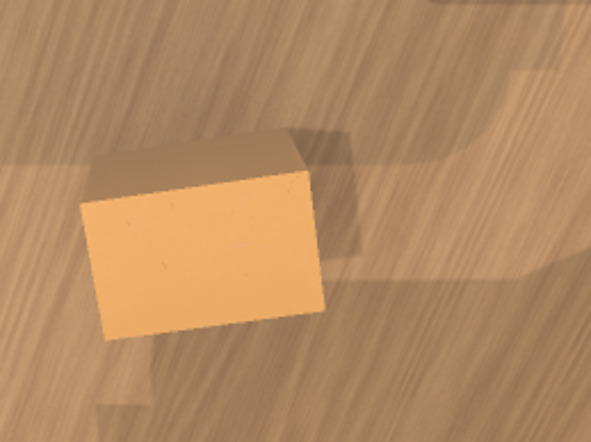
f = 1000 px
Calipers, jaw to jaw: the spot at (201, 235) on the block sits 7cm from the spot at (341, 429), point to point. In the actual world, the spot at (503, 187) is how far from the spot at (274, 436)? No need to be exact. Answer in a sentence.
The straight-line distance between the spot at (503, 187) and the spot at (274, 436) is 7cm.

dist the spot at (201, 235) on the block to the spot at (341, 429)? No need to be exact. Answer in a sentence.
The spot at (201, 235) on the block and the spot at (341, 429) are 7cm apart.

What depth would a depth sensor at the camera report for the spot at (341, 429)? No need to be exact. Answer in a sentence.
The depth of the spot at (341, 429) is 22cm.

